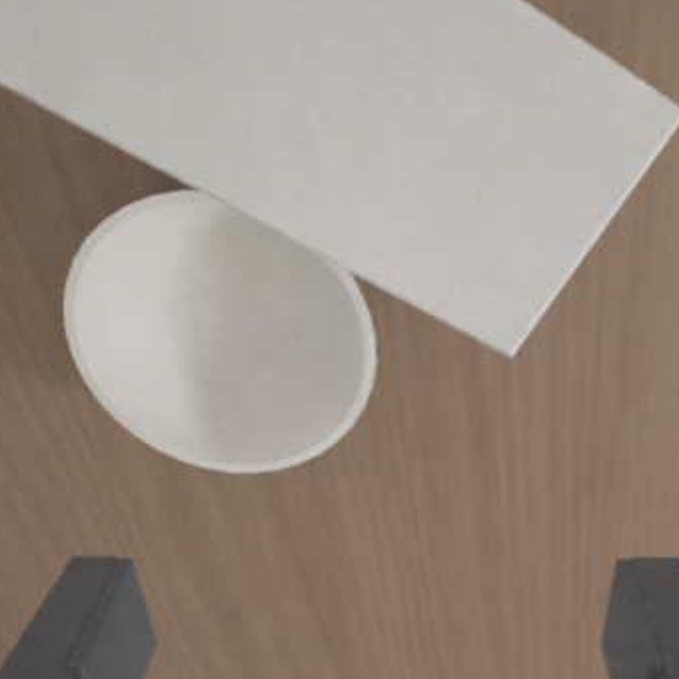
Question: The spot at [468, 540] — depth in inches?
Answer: 10.9 inches.

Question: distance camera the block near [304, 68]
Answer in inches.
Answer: 5.1 inches.

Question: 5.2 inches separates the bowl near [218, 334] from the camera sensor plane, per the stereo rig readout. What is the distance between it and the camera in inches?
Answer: 5.2 inches.

